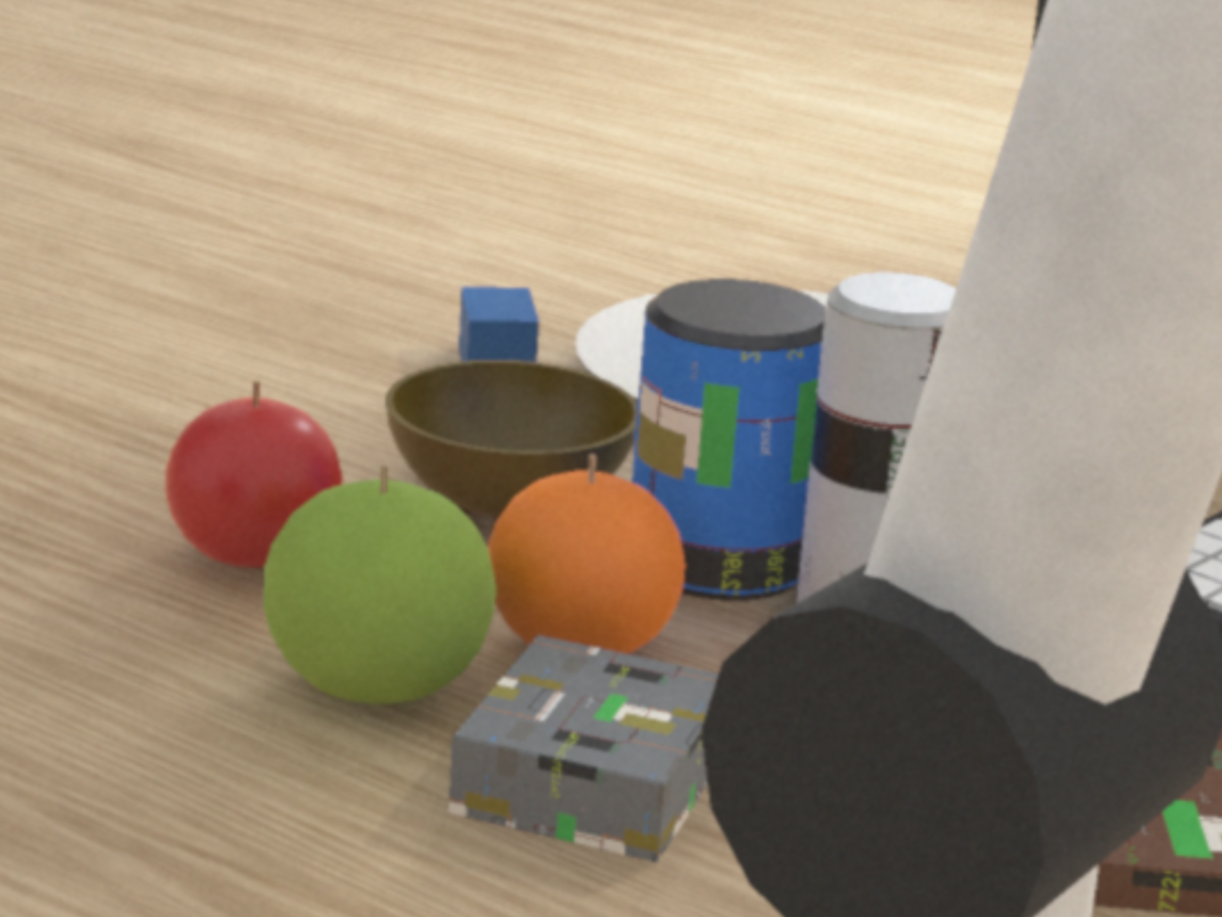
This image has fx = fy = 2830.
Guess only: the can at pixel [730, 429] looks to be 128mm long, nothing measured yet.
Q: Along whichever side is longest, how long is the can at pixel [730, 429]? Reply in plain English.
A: Around 126mm, longest side.
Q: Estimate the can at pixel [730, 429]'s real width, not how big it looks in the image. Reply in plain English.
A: Looks like 66mm.
